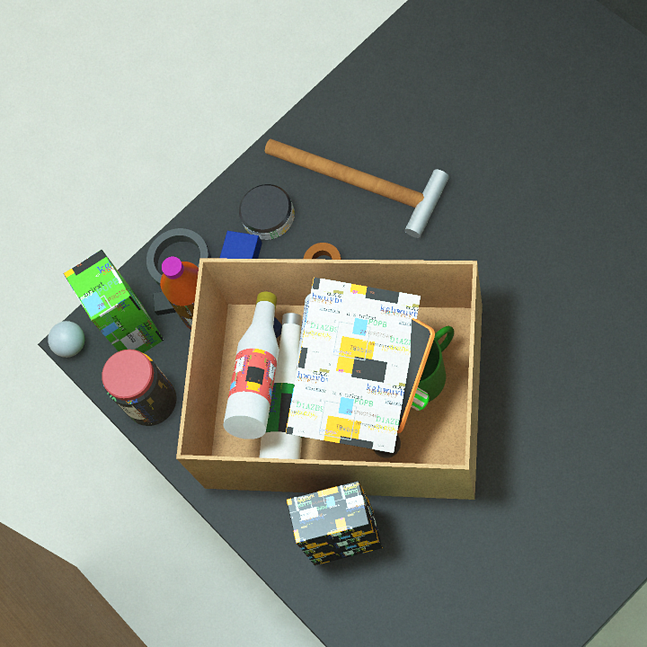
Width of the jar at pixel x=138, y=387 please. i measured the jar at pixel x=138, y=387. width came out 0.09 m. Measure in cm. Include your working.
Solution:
Real span ≈ 9.0 cm, as given
Answer: 9.0 cm
